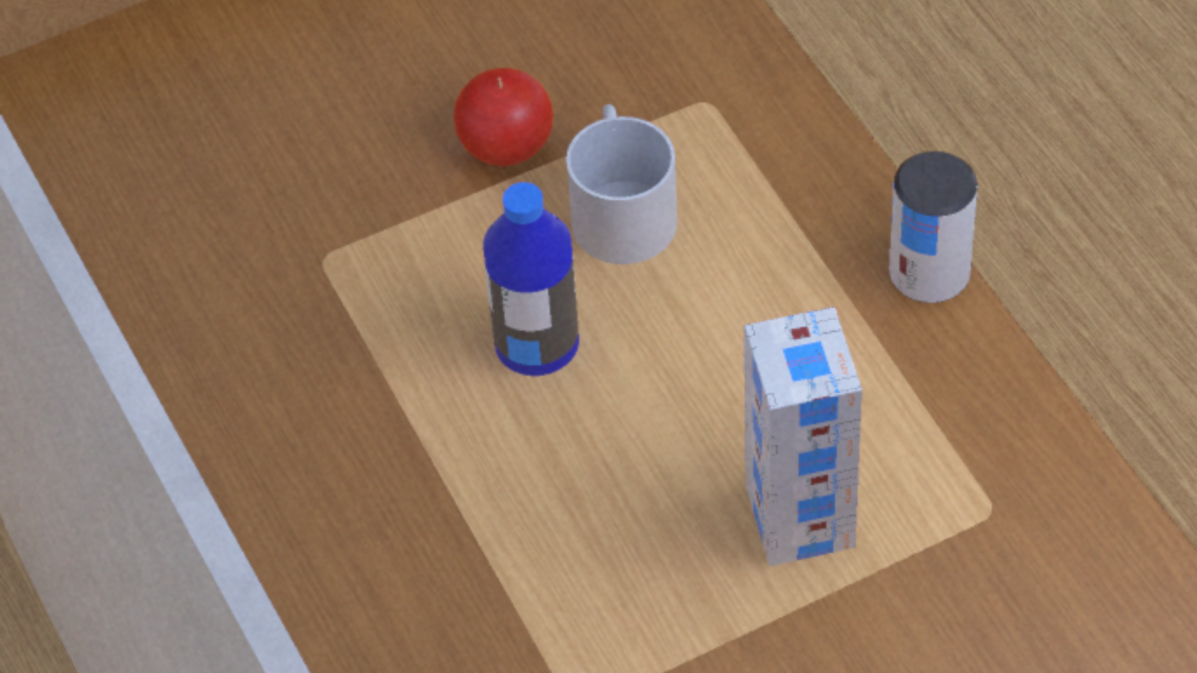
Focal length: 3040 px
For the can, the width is 0.06 m.
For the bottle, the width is 0.07 m.
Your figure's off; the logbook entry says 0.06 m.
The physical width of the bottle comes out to 0.06 m.
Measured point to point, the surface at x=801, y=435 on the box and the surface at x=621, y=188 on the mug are 0.39 m apart.
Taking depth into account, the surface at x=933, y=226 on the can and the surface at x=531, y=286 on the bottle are 0.29 m apart.
